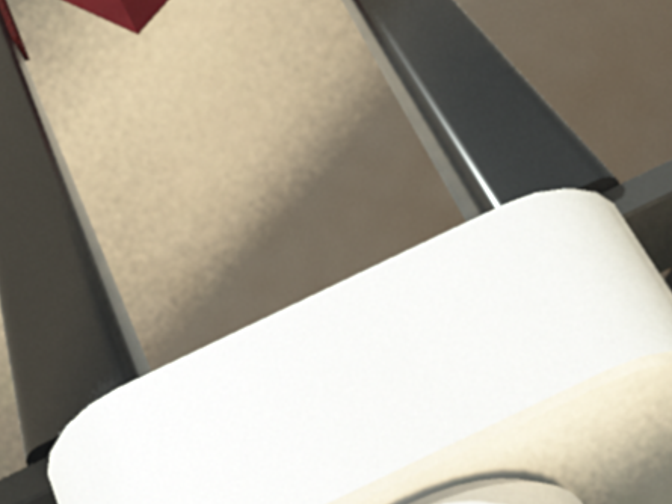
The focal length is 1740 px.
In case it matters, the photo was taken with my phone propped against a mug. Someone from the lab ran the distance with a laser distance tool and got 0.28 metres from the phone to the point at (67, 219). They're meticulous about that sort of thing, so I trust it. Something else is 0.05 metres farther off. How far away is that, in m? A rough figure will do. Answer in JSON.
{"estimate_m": 0.33}
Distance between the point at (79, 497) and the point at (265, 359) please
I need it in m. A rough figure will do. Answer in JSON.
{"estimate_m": 0.03}
